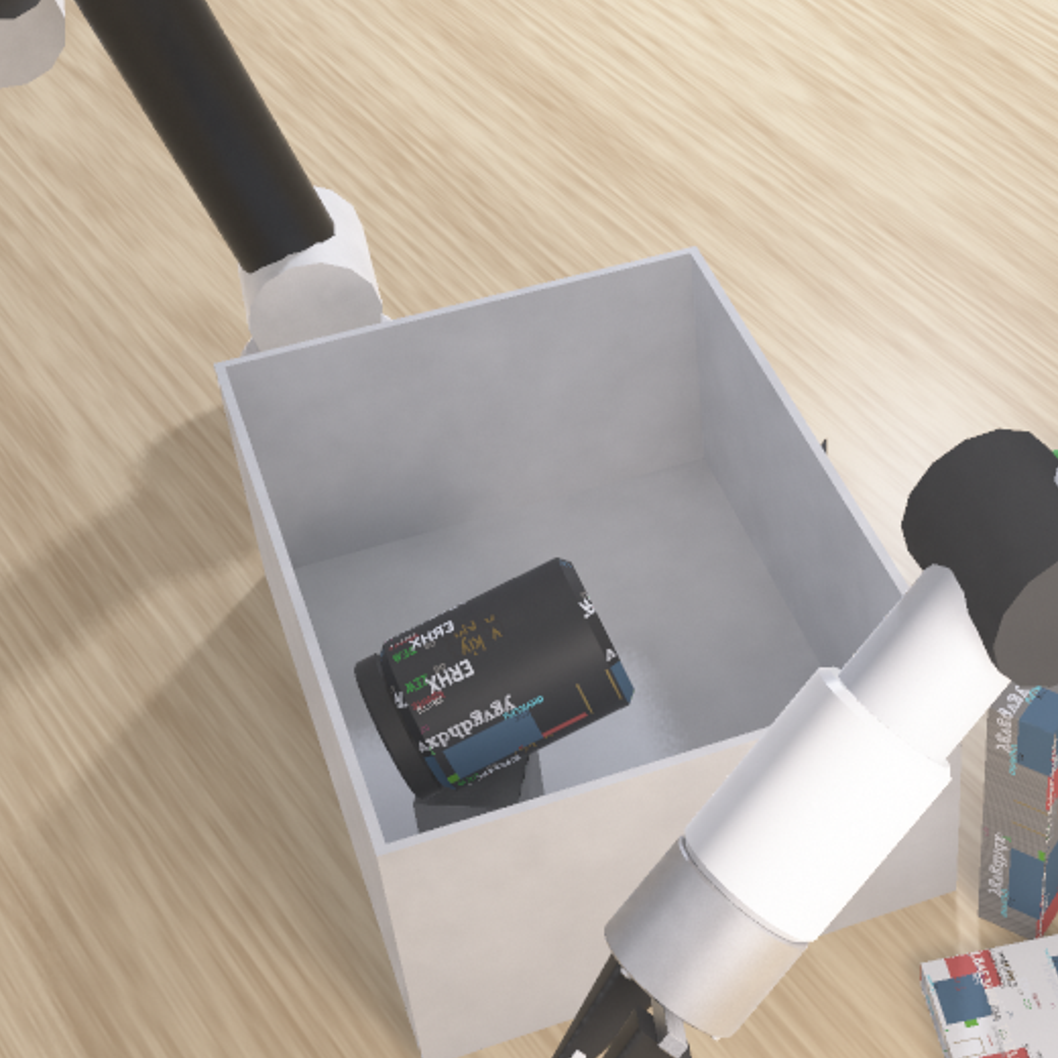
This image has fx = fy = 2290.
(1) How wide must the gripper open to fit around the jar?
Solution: approx. 8.6 centimetres
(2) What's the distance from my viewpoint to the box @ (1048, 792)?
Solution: approx. 114.9 centimetres
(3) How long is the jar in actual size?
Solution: approx. 12.6 centimetres
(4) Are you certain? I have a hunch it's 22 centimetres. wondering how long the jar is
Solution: approx. 12.6 centimetres
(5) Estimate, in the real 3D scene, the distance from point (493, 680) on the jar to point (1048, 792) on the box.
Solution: approx. 29 centimetres
